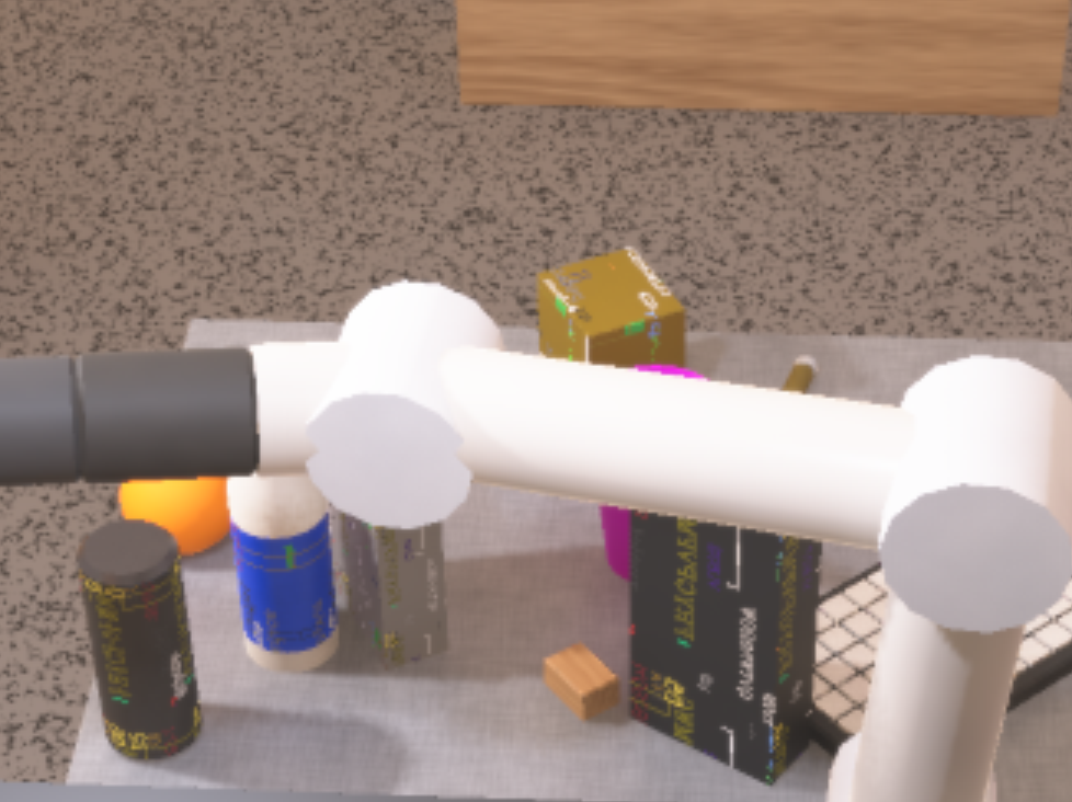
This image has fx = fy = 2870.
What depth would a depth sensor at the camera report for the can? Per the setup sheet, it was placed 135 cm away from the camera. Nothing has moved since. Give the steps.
Distance = 135.0 cm (as stated)
So the depth is 135.0 cm.
